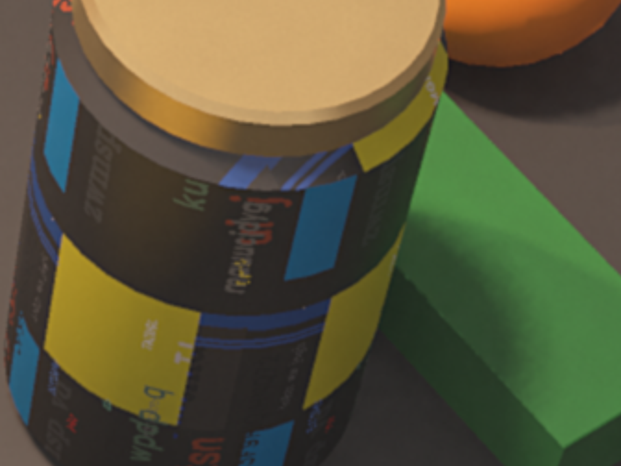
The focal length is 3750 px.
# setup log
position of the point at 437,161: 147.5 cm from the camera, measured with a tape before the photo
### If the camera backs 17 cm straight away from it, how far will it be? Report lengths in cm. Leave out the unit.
164.5

